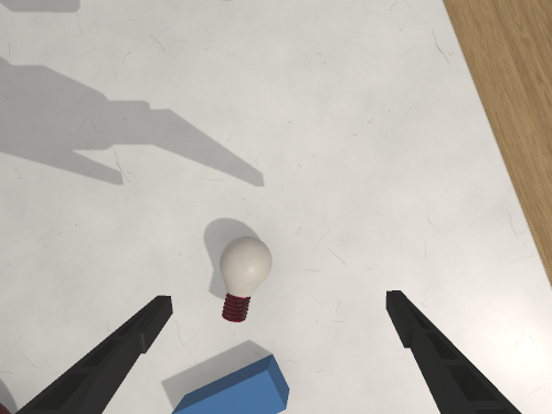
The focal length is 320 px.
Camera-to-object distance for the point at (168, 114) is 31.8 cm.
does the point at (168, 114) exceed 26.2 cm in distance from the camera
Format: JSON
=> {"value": true}
